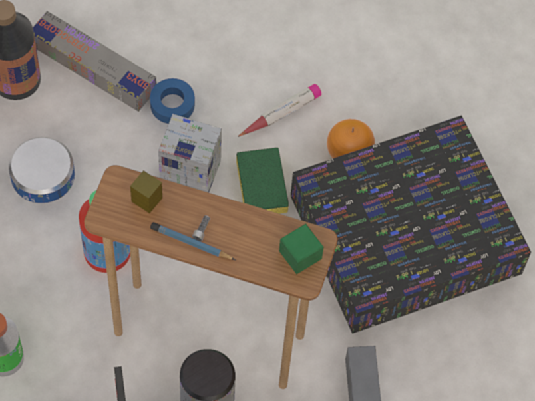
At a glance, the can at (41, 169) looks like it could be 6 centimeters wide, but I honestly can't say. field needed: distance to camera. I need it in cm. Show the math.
True size ≈ 8.3 cm
Opposite edges: (10, 175), (73, 164)
Apparent size = √((73 − 10)² + (175 − 164)²) = 64 px
Focal length ≈ 1690 px
Depth = focal length × true size / apparent size = 1690 × 8.3 / 64 = 219.2 cm
